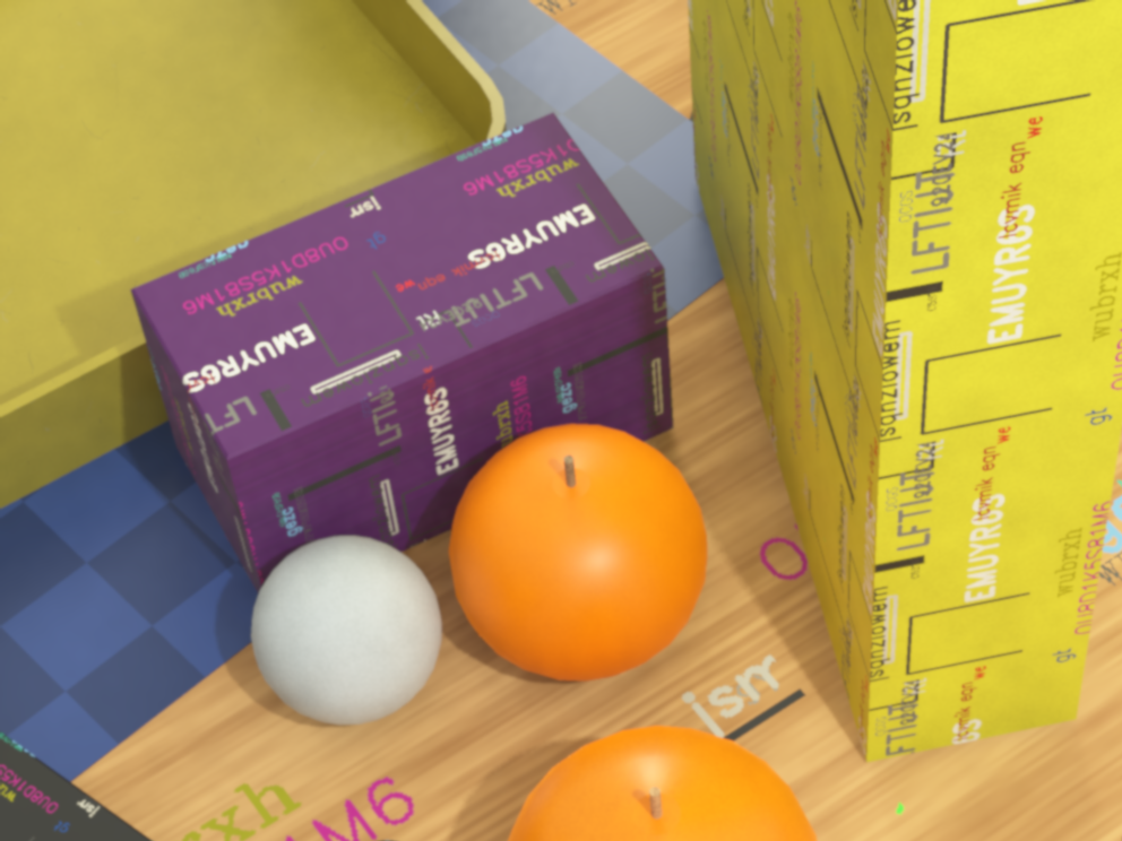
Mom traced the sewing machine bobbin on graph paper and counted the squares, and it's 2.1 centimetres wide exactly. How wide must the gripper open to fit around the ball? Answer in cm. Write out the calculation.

Depth ~ 71.7 cm
Endpoints: (280, 696), (413, 564)
Span in pixels = sqrt((413 - 280)**2 + (696 - 564)**2) = 187 px
Focal length ~ 2870 px
True span = depth * span in pixels / focal length = 71.7 * 187 / 2870 = 4.7 cm
